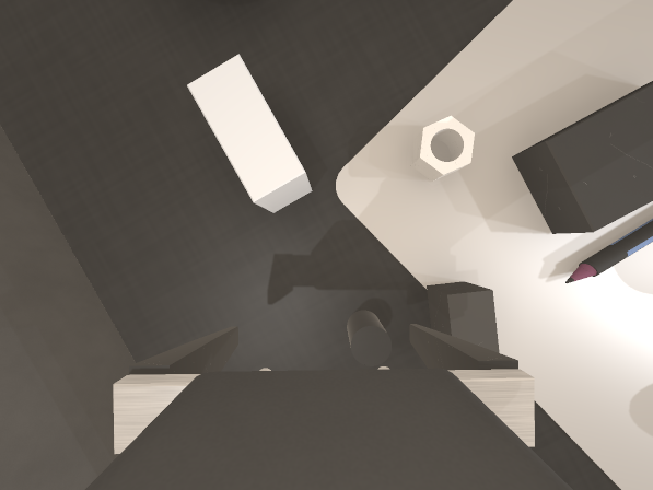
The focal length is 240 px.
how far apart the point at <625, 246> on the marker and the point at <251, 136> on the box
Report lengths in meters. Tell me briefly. Roughly 0.243 meters.
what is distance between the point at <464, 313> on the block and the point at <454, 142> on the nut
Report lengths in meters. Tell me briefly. About 0.11 meters apart.
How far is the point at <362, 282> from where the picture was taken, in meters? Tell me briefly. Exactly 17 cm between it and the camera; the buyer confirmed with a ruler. The stated value is 0.17 meters.
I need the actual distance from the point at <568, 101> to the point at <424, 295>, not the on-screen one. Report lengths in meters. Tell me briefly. 0.162 meters
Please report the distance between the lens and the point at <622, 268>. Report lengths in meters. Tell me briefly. Depth: 0.166 meters.
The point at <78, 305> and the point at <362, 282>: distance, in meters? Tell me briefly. It comes to 0.351 meters.
